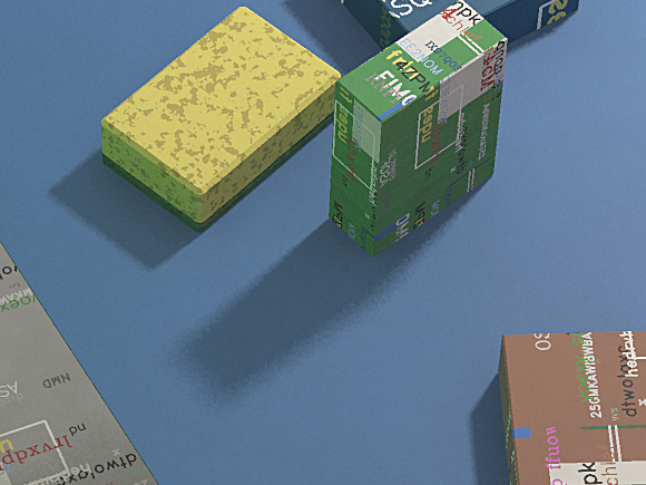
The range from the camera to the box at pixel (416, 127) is 153 cm.
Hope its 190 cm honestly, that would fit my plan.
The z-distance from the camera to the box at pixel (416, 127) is 153 cm.
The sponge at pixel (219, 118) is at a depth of 159 cm.
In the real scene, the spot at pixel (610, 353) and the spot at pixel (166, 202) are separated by 21 cm, point to point.
